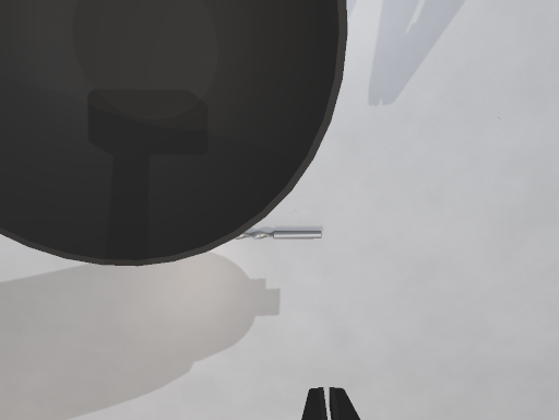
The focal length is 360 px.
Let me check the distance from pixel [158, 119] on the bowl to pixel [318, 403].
Around 15.7 cm.

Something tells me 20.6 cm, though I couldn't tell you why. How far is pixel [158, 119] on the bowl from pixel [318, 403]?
Around 15.7 cm.

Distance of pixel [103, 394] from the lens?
Around 28 cm.

